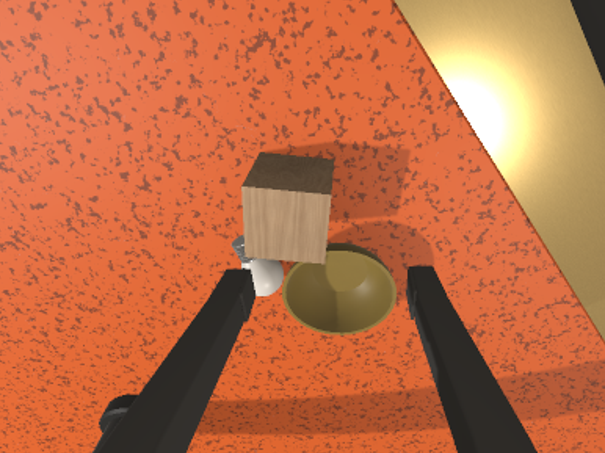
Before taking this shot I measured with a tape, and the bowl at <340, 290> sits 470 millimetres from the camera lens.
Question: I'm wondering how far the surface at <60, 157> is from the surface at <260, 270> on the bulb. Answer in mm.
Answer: 235

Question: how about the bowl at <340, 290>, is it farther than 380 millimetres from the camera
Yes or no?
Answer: Yes

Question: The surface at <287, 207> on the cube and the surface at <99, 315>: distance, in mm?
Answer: 366

